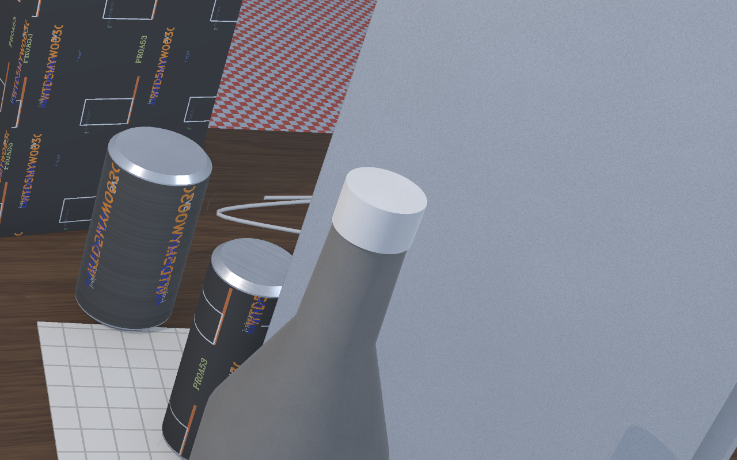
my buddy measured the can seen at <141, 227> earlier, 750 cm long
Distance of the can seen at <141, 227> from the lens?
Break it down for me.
750 cm can't be right, so I'll go by the picture.
True span ≈ 13.4 cm
Edge pixels: (117, 329), (166, 130)
Apparent span = √((166 − 117)² + (329 − 130)²) = 205 px
Focal length ≈ 1230 px
Distance = focal length × true span / apparent span = 1230 × 13.4 / 205 = 80.4 cm
